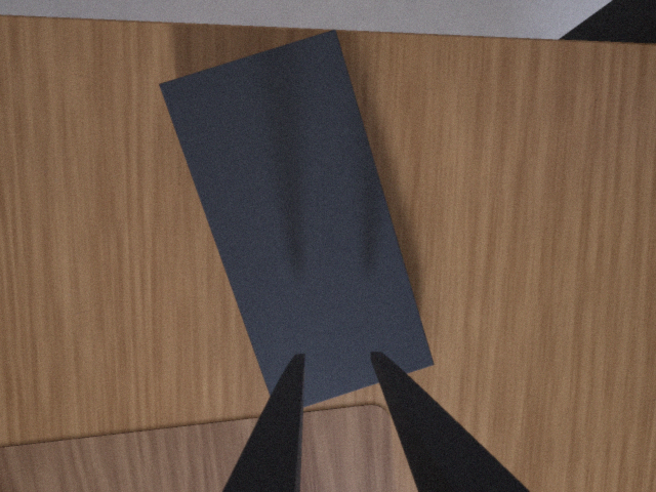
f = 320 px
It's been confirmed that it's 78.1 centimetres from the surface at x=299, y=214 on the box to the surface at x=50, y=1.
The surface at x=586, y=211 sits 12.8 centimetres from the camera.
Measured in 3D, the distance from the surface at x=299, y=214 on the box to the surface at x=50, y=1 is 78.1 centimetres.
